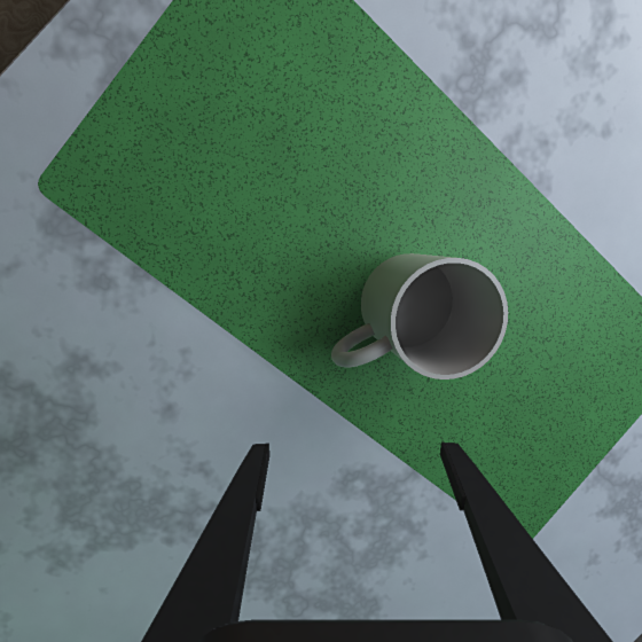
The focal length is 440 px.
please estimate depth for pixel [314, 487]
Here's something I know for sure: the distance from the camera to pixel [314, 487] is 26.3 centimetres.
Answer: That's 26.3 centimetres.
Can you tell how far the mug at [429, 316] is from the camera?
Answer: The depth is 25 centimetres.
